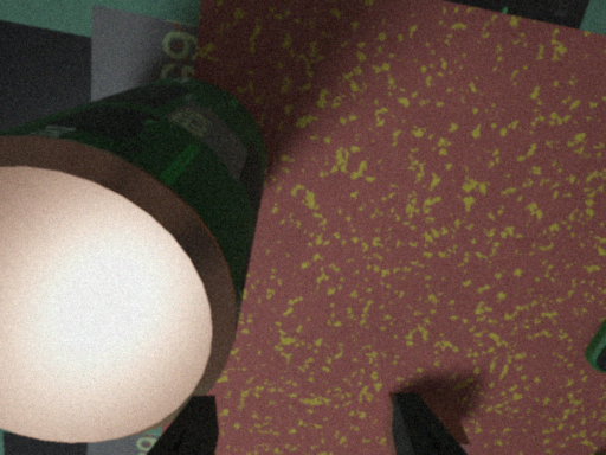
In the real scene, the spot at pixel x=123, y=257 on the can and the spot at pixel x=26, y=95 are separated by 15 cm, point to point.
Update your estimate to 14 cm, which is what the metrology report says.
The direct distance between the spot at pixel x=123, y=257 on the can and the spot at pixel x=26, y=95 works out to 14 cm.
